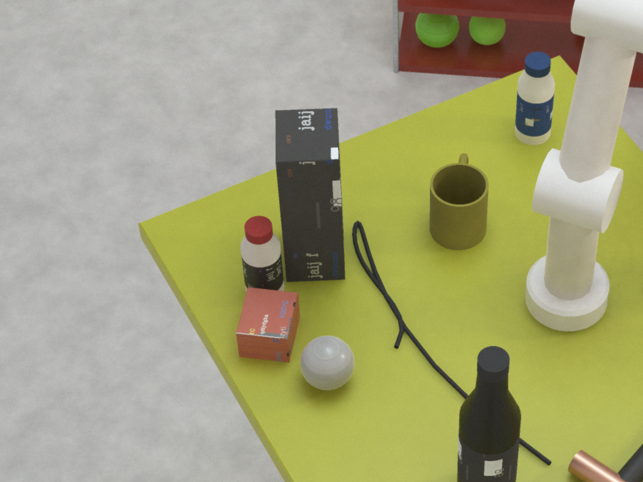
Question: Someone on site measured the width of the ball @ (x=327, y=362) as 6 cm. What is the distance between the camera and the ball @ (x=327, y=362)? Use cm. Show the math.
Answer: Physical size = 6.0 cm (as stated)
Edge pixels: (300, 362), (354, 362)
Size in pixels = 354 - 300 = 54 px
Focal length ≈ 1750 px
Distance = focal length · physical size / size in pixels = 1750 · 6.0 / 54 = 194.4 cm
